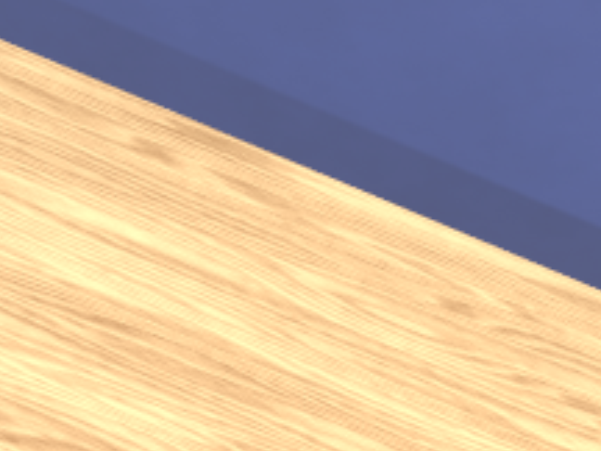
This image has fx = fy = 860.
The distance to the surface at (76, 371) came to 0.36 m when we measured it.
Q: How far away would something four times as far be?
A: 1.44 m
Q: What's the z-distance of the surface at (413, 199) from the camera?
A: ~0.732 m
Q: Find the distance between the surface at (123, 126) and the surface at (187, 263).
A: ~0.077 m
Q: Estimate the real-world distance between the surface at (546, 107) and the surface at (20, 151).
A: ~0.363 m
